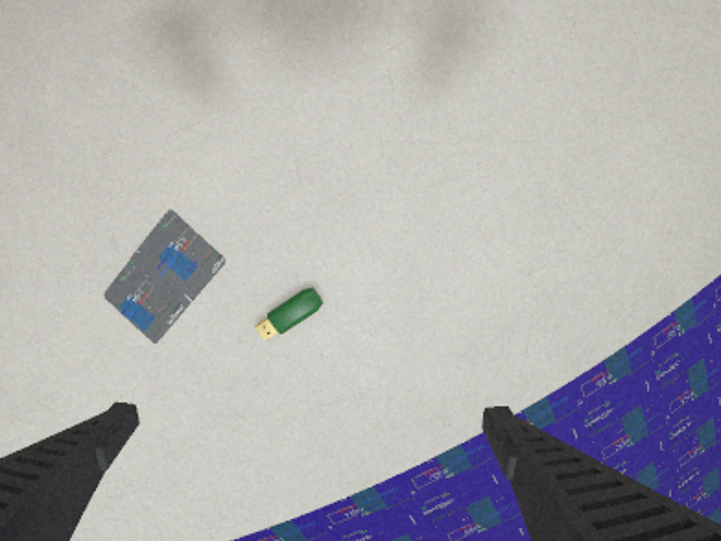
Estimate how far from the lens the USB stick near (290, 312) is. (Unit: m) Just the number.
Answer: 0.319
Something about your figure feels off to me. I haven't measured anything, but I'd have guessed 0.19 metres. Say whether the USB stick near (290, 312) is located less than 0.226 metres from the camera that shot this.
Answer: No.
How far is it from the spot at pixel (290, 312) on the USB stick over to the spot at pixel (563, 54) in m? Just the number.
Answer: 0.264
